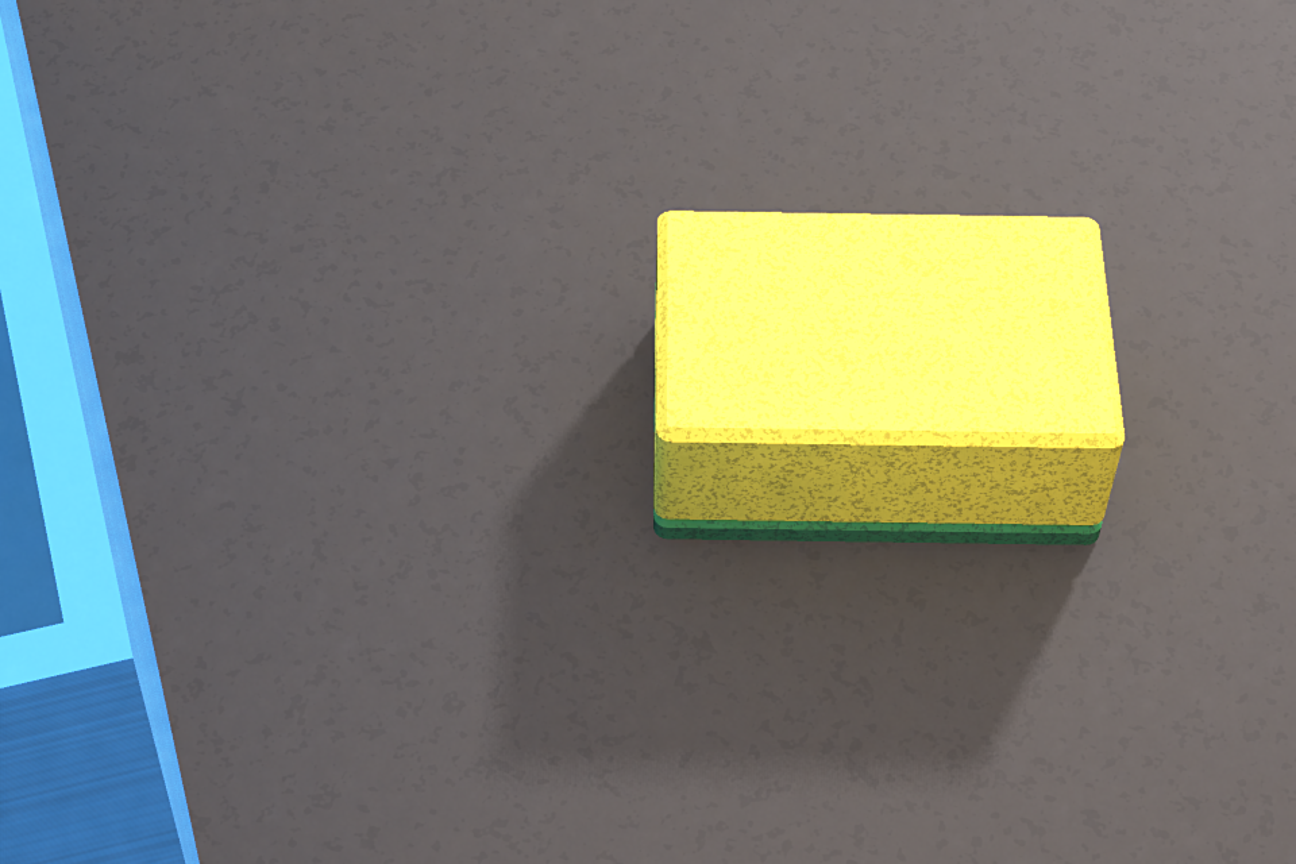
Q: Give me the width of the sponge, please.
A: 0.089 meters
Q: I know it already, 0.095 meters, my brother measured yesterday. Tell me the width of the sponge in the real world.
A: 0.095 meters
